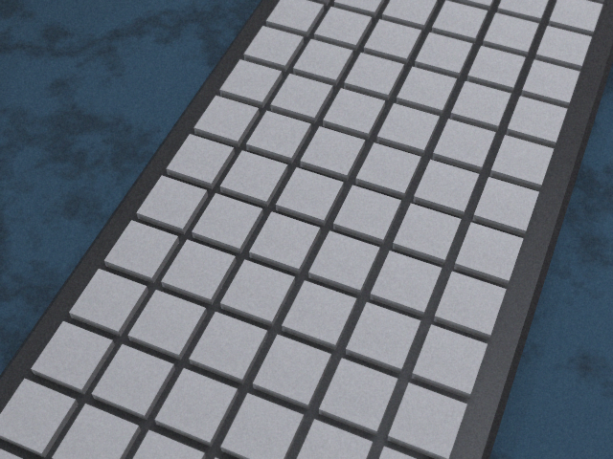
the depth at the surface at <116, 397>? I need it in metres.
0.225 metres.
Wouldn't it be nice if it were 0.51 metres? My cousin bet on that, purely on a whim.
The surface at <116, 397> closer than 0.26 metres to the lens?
Yes.
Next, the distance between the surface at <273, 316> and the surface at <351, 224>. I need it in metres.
0.039 metres.
